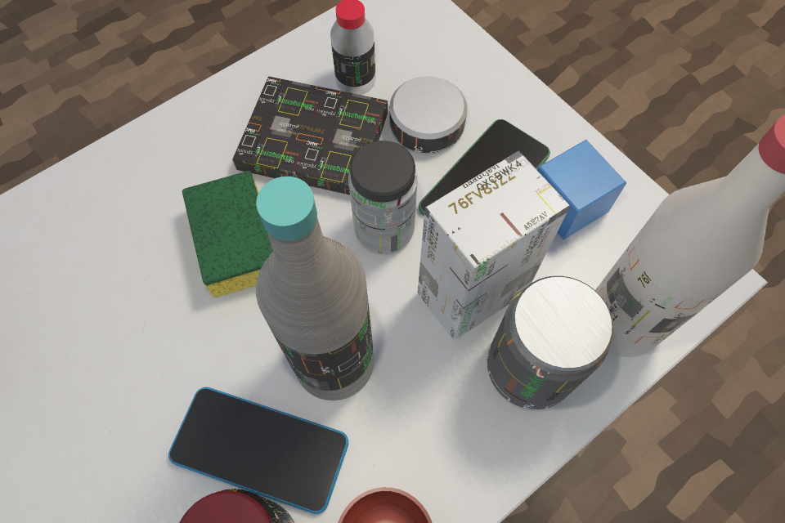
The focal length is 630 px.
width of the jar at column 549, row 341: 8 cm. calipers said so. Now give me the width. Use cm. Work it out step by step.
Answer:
Physical size ≈ 8.0 cm (as stated)
Answer: 8.0 cm
